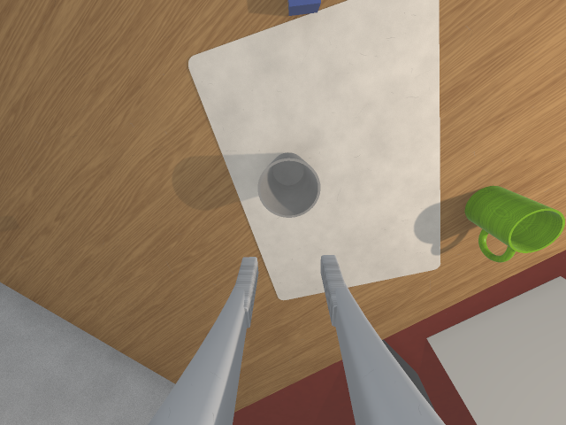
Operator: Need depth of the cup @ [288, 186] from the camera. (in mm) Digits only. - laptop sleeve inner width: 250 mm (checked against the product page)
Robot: 369
